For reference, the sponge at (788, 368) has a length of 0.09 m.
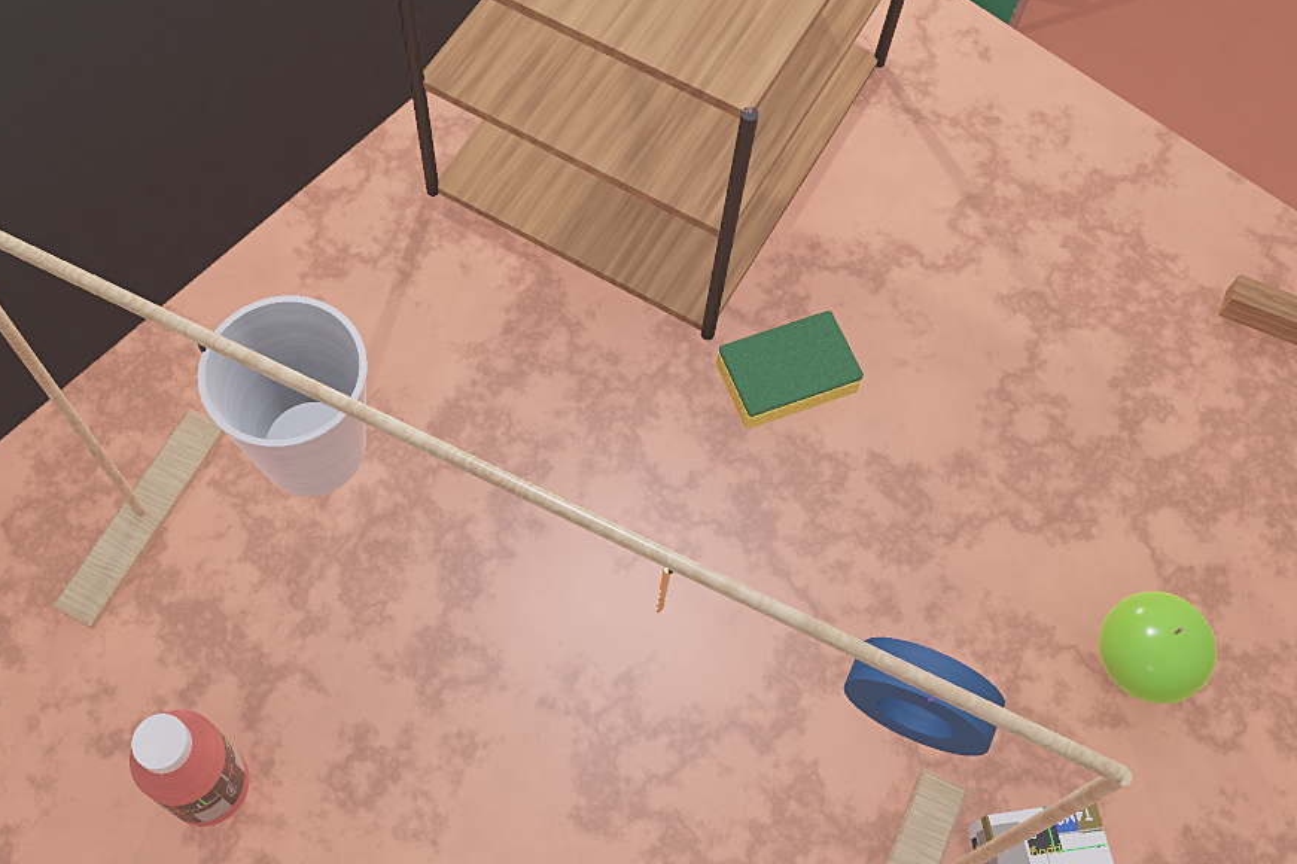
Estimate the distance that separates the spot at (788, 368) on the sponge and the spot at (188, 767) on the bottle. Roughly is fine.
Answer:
0.46 m.
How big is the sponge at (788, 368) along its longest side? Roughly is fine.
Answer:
0.09 m.
